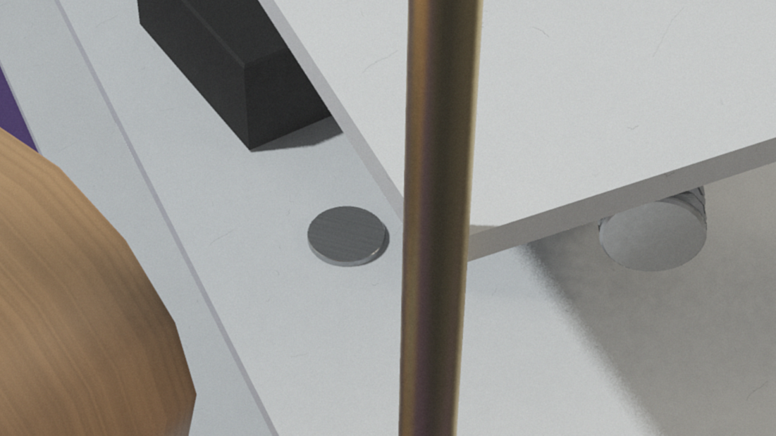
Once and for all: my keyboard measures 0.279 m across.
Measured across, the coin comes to 0.02 m.
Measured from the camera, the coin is 0.434 m away.
